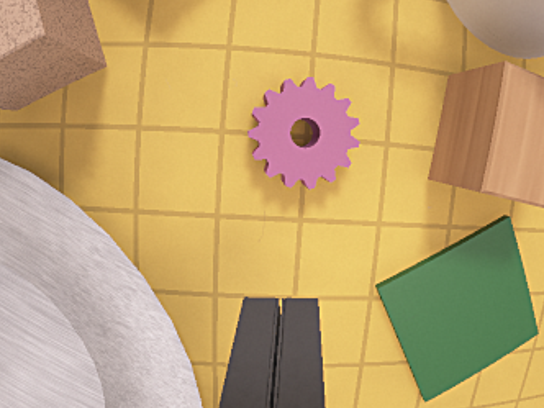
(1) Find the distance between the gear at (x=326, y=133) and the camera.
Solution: approx. 14.9 centimetres
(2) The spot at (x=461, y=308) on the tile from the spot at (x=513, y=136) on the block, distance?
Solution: approx. 8.8 centimetres
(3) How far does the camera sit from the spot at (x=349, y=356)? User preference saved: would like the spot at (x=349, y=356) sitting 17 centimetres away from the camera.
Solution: approx. 18.2 centimetres
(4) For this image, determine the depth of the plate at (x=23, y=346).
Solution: approx. 16.7 centimetres
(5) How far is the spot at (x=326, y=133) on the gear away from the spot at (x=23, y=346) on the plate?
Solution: approx. 16.2 centimetres
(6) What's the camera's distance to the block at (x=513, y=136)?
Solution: approx. 12.5 centimetres
